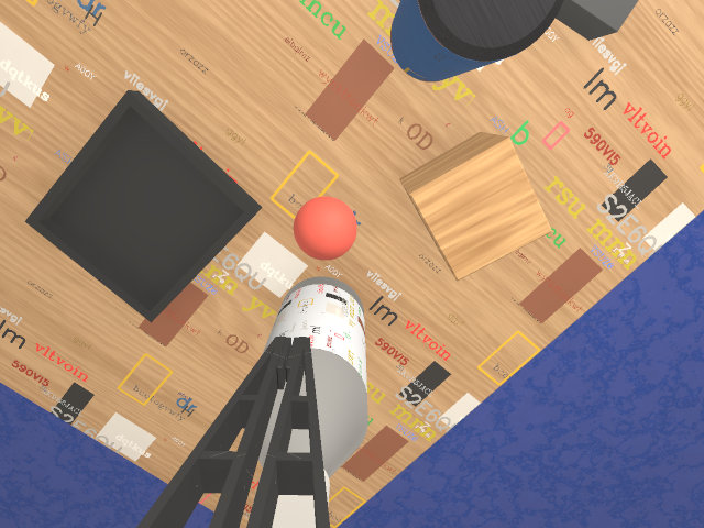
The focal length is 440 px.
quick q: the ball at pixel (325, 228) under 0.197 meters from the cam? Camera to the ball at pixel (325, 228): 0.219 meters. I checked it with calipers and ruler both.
No
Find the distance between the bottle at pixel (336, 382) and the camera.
Roughly 0.171 meters
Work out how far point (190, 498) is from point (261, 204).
Roughly 0.199 meters
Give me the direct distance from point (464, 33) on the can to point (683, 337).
Roughly 1.194 meters
